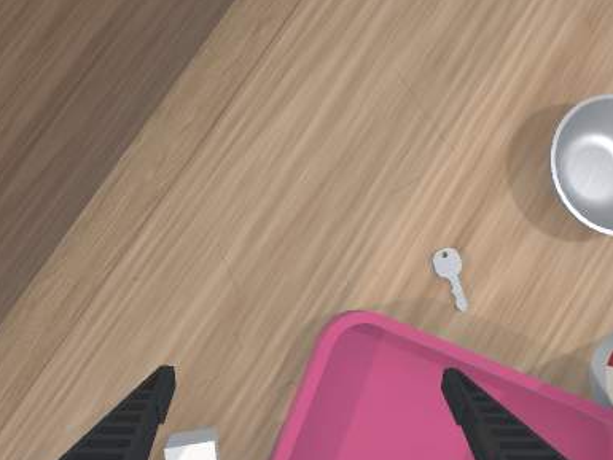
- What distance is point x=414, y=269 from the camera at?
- 0.323 m
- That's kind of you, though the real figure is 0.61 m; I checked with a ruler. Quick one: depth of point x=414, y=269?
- 0.61 m
